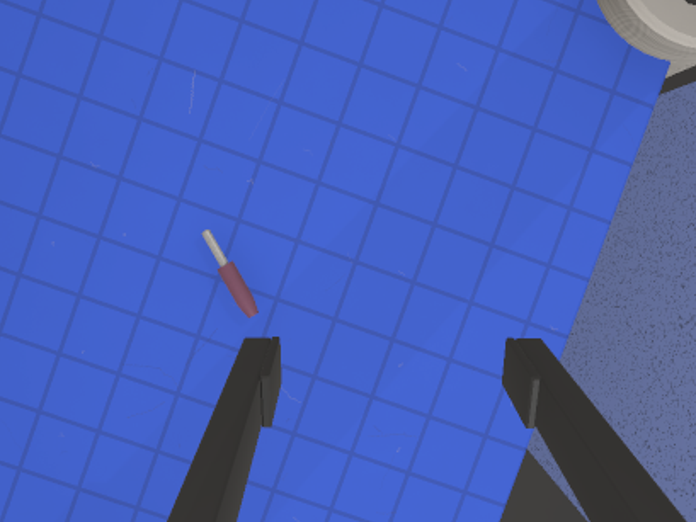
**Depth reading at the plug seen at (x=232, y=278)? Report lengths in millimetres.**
222mm

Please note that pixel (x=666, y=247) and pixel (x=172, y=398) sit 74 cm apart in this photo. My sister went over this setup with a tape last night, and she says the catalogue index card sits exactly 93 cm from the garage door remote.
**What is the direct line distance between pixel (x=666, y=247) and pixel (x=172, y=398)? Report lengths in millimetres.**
740mm

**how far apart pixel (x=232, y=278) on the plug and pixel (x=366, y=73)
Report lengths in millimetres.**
111mm

